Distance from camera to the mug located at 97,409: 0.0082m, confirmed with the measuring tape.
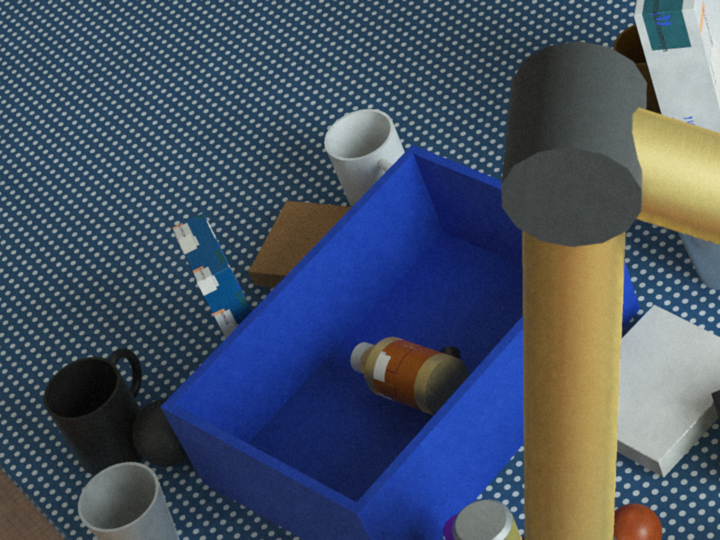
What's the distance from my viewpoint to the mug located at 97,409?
About 2.26m, going by the photo. Is 0.0082m a typo?

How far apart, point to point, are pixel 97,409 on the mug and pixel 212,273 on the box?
0.18m

